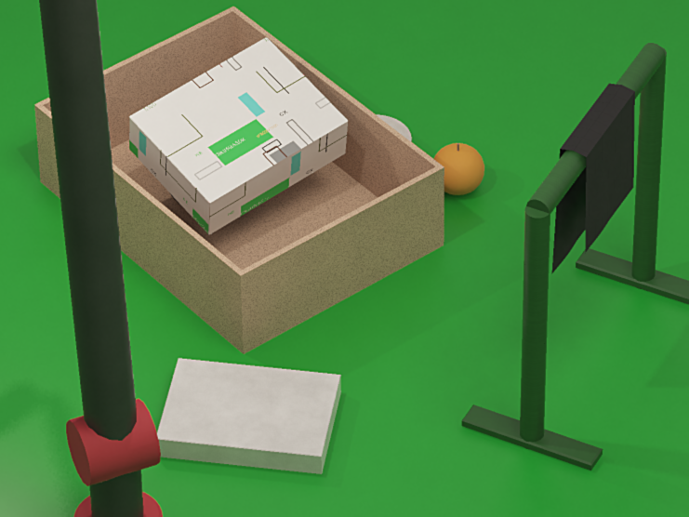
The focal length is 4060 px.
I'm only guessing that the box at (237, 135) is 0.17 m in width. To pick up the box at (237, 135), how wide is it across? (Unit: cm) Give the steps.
Distance from the camera ≈ 478.3 cm
Edge pixels: (160, 180), (315, 88)
Size in pixels = √((315 − 160)² + (180 − 88)²) = 180 px
Physical size = distance from the camera × size in pixels ÷ focal length = 478.3 × 180 ÷ 4060 = 21.2 cm
